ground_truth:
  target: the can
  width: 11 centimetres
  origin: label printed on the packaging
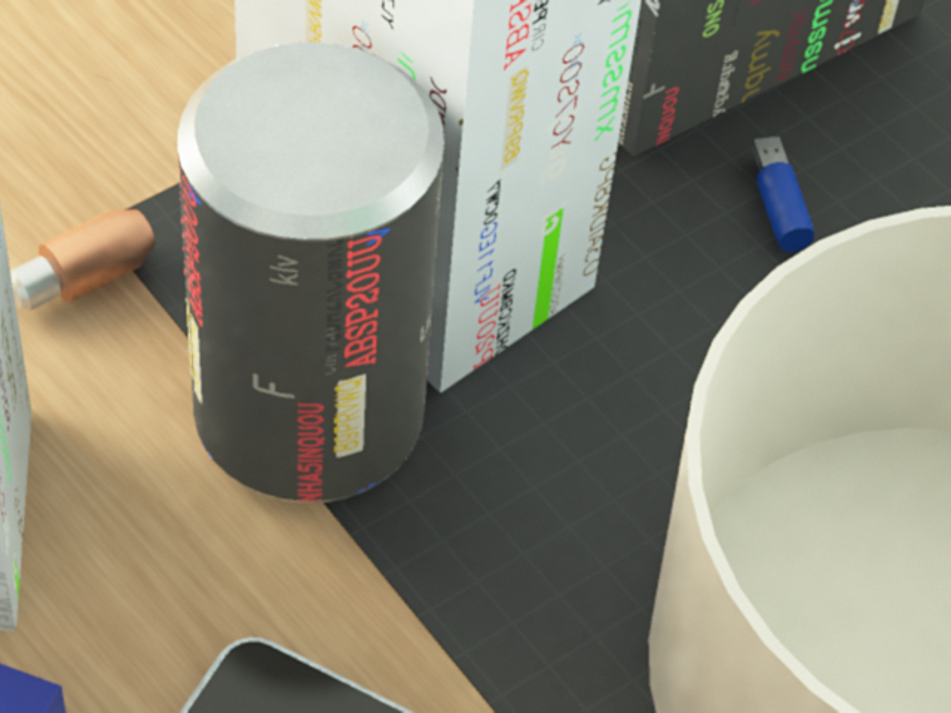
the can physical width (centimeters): 11
